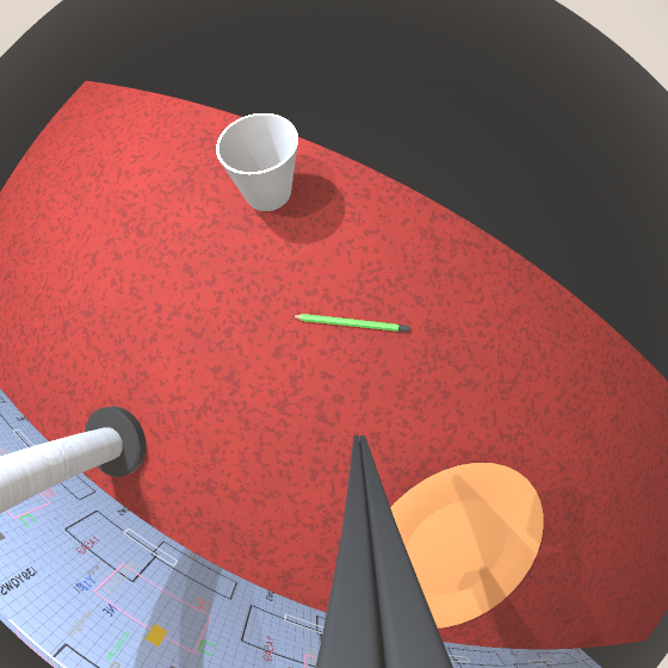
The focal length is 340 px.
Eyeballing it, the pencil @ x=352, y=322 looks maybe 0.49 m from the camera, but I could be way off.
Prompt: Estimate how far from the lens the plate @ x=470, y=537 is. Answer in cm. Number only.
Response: 36.2

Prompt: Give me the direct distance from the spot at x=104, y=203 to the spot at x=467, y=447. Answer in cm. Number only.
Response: 61.1

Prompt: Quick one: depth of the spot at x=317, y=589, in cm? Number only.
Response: 34.7

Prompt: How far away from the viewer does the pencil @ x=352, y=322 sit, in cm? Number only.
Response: 38.5

